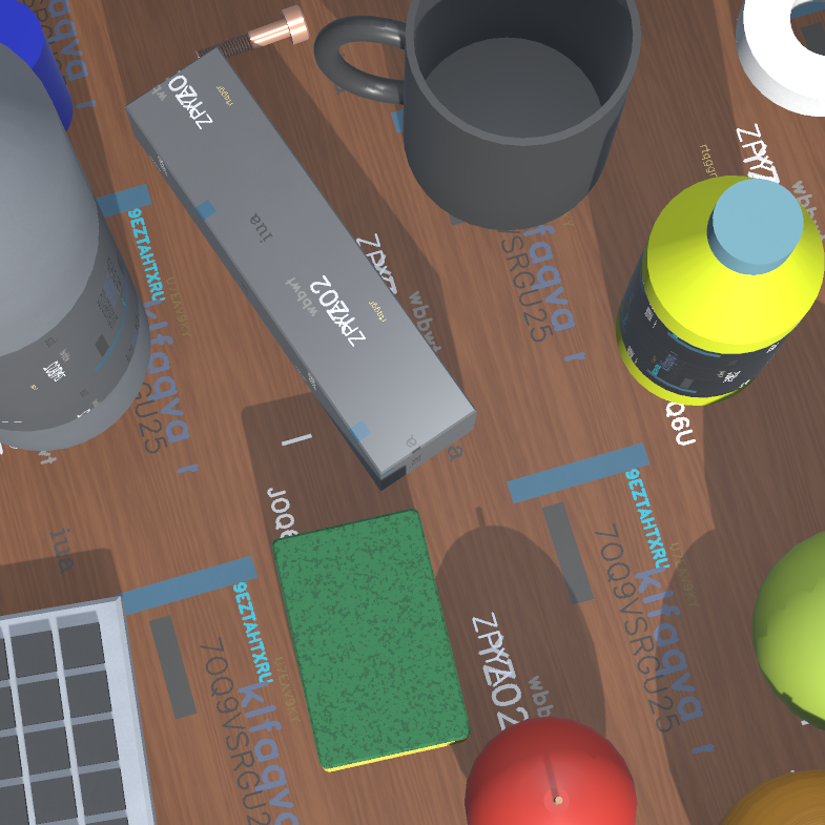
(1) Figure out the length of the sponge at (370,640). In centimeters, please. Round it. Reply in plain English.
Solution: 9 cm.
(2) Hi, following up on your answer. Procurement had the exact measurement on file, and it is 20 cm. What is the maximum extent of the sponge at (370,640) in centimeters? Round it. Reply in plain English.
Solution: It's 20 cm.
